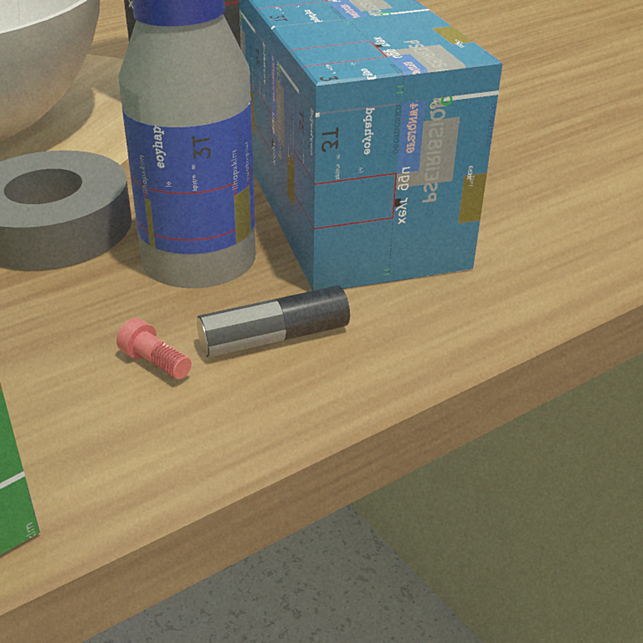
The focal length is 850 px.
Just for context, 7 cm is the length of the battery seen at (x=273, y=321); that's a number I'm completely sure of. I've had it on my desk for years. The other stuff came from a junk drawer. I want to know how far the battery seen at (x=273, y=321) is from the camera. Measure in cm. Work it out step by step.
Actual size ≈ 7.0 cm, as given
Edge pixels: (198, 337), (348, 304)
Apparent size = √((348 - 198)² + (337 - 304)²) = 154 px
Distance from the camera = focal length · actual size / apparent size = 850 · 7.0 / 154 = 38.6 cm
